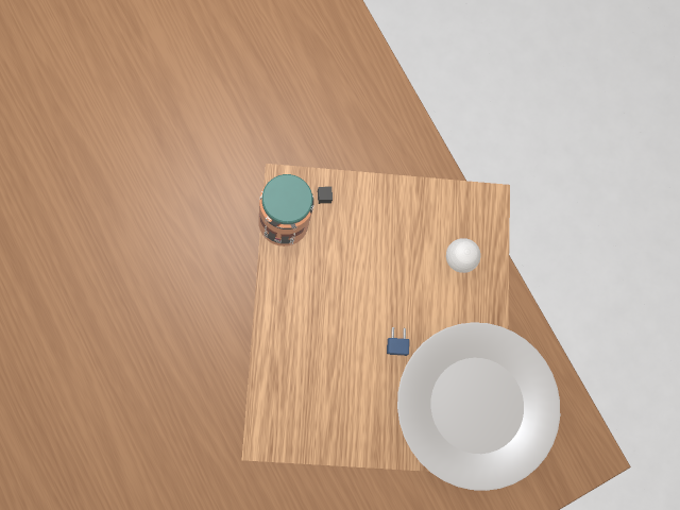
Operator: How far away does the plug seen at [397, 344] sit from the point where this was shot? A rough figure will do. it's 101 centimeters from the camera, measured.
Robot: Measured from the camera, the plug seen at [397, 344] is 101 centimeters away.
